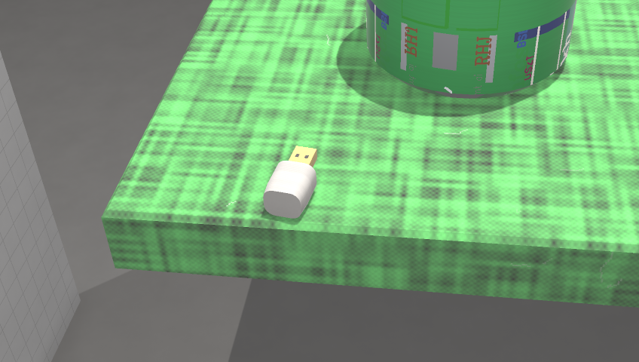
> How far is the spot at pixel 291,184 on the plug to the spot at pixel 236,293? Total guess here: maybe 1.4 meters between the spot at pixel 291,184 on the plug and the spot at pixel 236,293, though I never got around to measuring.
0.875 meters
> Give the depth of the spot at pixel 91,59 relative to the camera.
1.648 meters
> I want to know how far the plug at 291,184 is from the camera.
0.299 meters
